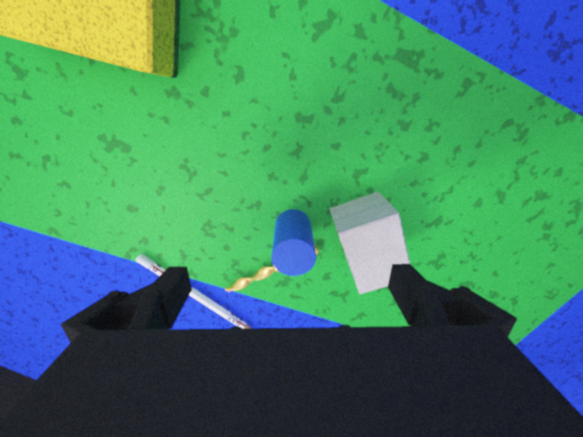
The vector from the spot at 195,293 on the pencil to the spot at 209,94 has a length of 16.9 centimeters.
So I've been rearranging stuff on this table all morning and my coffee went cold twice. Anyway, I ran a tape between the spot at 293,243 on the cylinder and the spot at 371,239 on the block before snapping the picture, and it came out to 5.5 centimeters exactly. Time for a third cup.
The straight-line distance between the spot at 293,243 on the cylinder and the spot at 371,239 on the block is 5.5 centimeters.
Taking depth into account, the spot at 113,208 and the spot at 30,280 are 13.3 centimeters apart.
